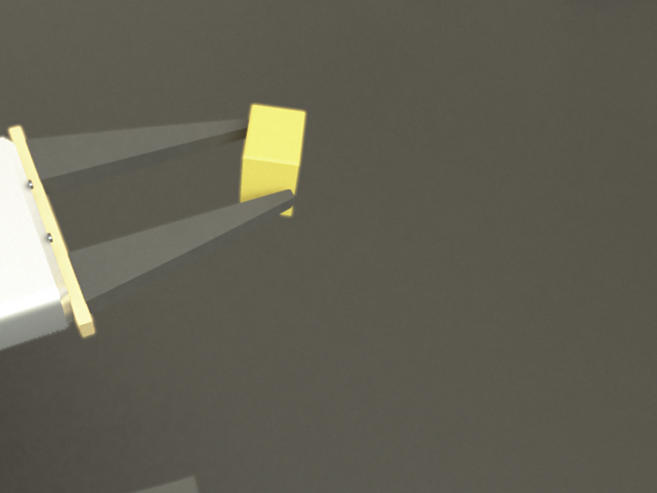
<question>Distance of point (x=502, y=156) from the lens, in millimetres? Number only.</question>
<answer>2143</answer>
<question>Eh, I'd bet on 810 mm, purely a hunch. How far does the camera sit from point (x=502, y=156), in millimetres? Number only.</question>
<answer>2143</answer>
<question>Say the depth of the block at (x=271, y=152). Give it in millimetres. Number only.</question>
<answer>407</answer>
